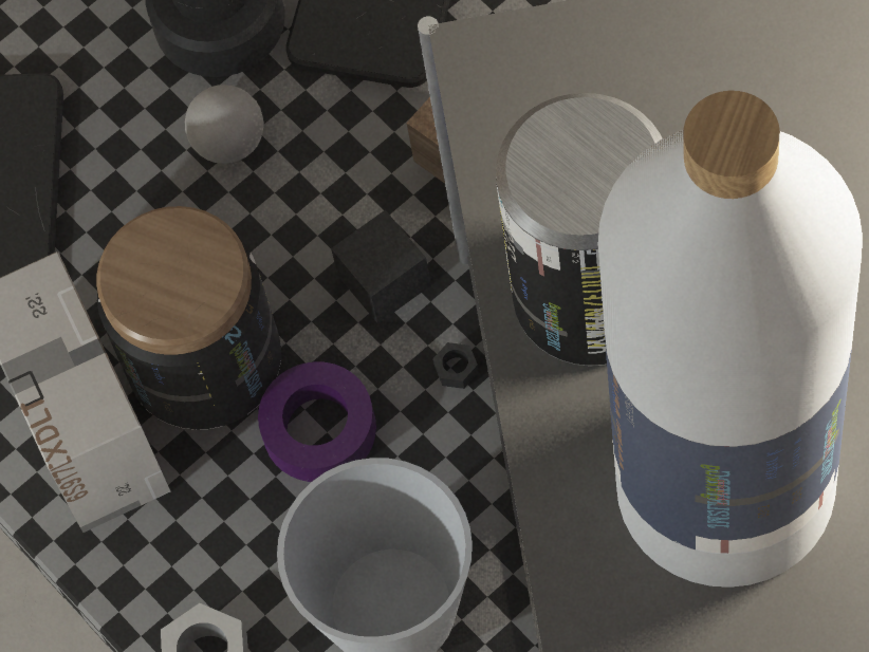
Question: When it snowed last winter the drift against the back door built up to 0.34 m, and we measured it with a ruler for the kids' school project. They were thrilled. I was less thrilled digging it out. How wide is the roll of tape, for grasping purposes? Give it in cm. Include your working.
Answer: Depth ≈ 151.2 cm
Opposite edges: (263, 441), (368, 395)
Span in pixels = sqrt((368 - 263)^2 + (441 - 395)^2) = 115 px
Focal length ≈ 3120 px
Physical span = depth * span in pixels / focal length = 151.2 * 115 / 3120 = 5.6 cm
